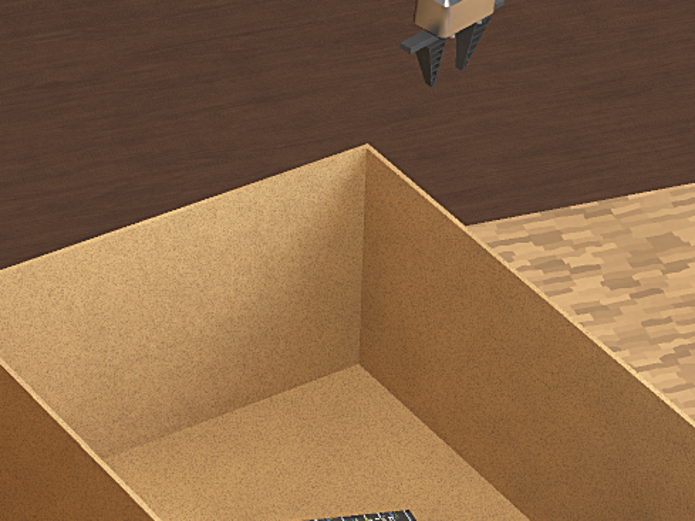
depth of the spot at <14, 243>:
5.07 m
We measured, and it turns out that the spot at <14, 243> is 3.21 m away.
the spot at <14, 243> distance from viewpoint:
3.21 m
